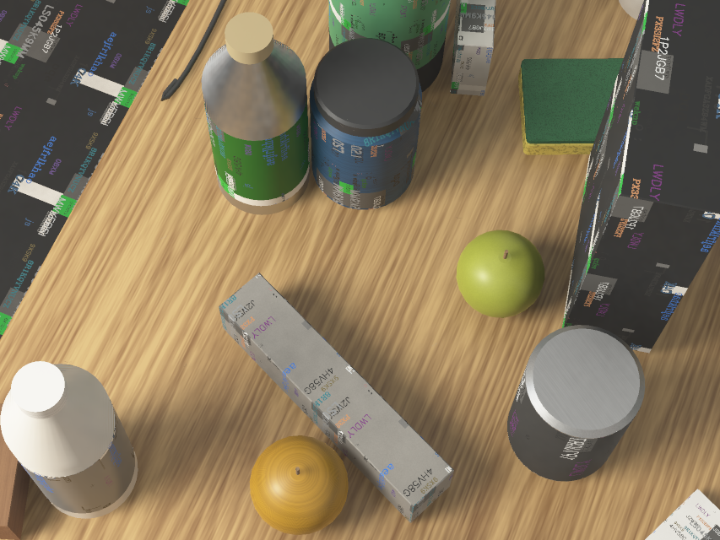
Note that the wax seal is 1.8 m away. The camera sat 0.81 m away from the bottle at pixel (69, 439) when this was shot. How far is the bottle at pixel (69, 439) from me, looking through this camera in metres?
0.81 m
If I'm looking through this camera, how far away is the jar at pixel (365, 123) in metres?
0.916 m
